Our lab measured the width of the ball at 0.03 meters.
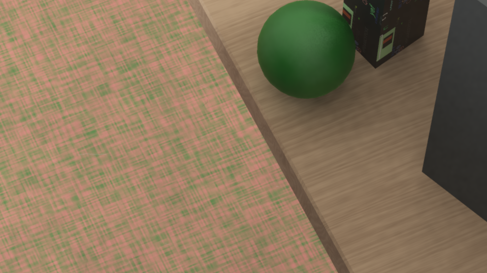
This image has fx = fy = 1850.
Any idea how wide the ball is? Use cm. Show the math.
Real size: about 3.0 cm (from the question)
So the width is 3.0 cm.
